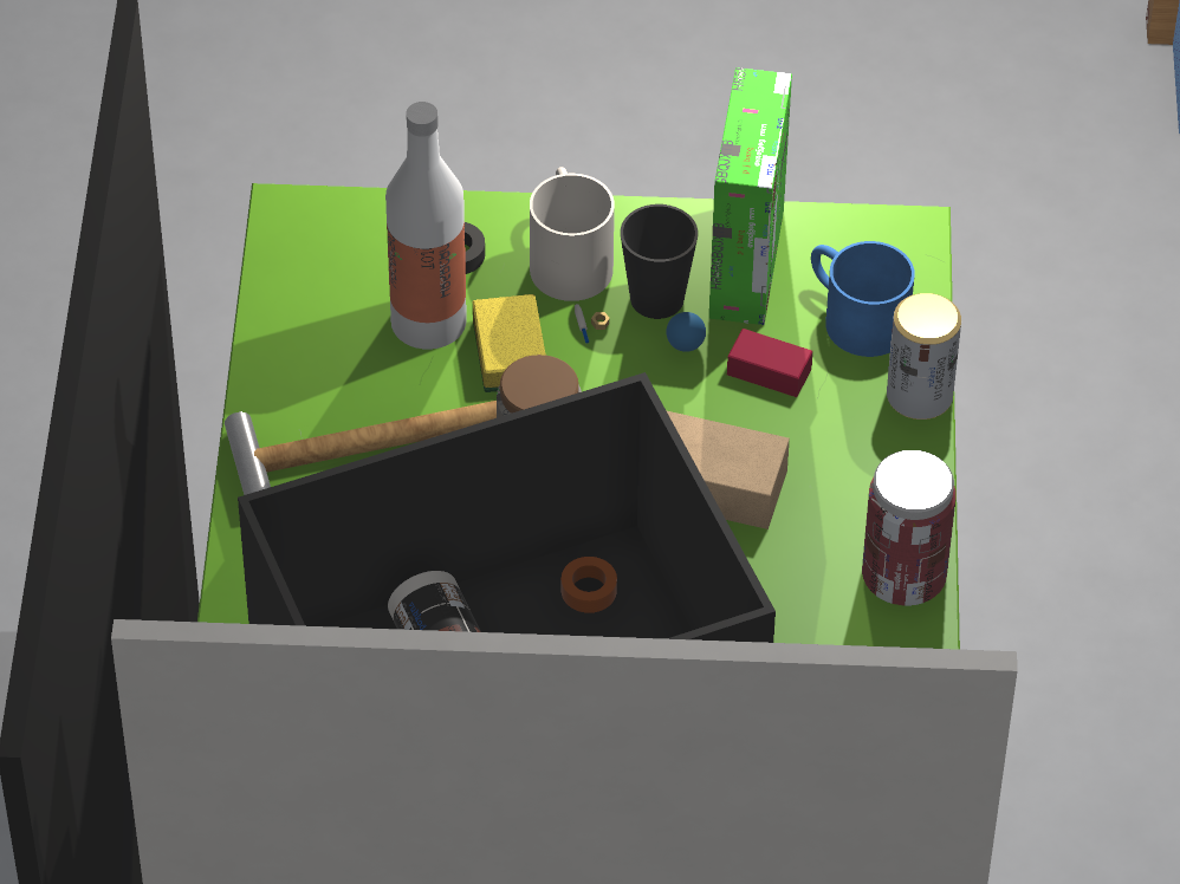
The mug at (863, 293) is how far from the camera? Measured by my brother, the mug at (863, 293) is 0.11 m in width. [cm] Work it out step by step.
Physical size ~ 11.0 cm (given)
Endpoints: (827, 302), (912, 295)
Apparent size = sqrt((912 - 827)**2 + (302 - 295)**2) = 85 px
Focal length ~ 4260 px
Distance = focal length * physical size / apparent size = 4260 * 11.0 / 85 = 551.3 cm
